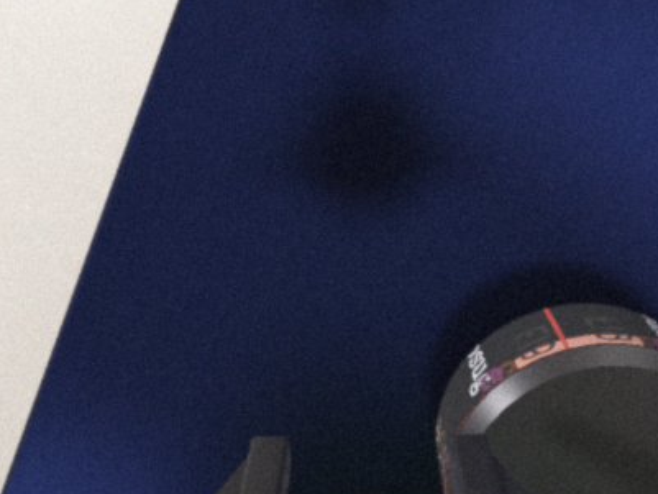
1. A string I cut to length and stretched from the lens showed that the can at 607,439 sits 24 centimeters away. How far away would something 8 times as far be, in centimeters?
192 centimeters
